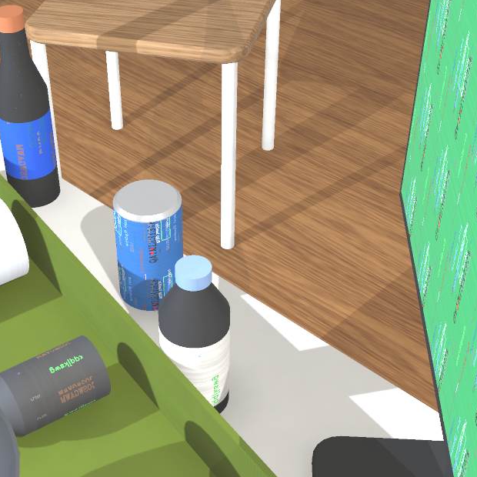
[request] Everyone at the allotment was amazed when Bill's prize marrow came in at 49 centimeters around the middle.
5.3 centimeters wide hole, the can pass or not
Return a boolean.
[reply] false
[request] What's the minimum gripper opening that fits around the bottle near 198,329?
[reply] about 5.9 centimeters
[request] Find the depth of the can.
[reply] about 90.6 centimeters
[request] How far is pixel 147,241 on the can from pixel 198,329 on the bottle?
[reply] about 14.6 centimeters
